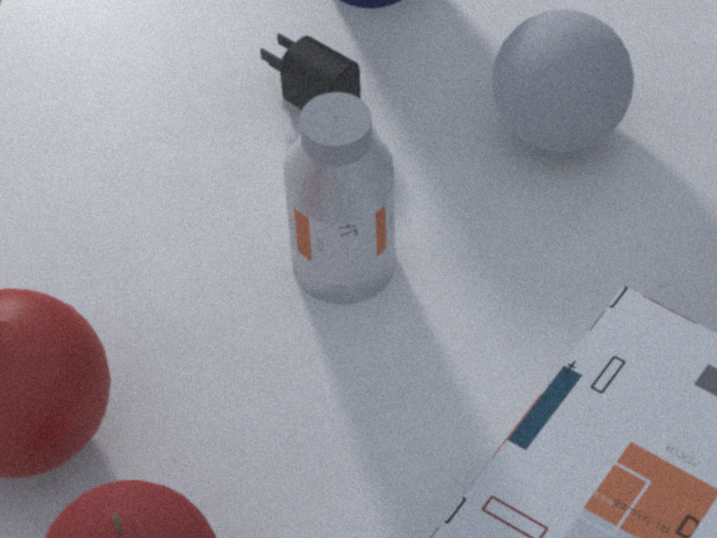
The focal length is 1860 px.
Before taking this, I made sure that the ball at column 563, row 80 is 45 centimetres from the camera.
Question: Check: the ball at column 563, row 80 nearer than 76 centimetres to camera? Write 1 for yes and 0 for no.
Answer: 1

